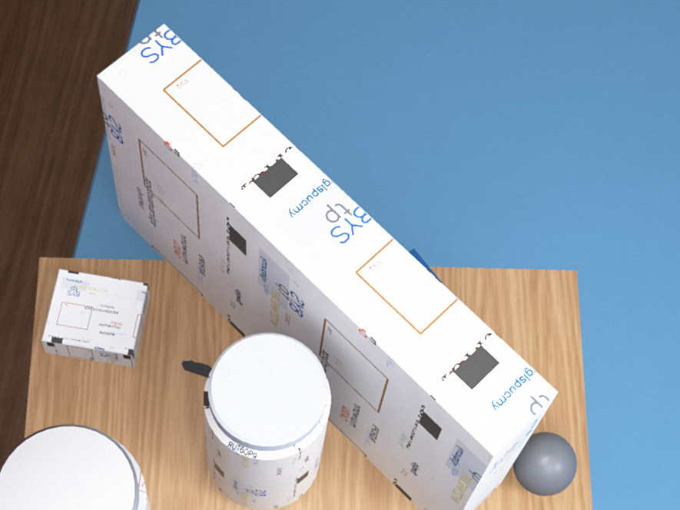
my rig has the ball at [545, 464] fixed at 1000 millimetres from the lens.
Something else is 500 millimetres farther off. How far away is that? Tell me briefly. It works out to 1500 millimetres.
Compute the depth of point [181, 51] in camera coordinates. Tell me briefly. Along the camera's viewing axis, point [181, 51] is 922 millimetres out.
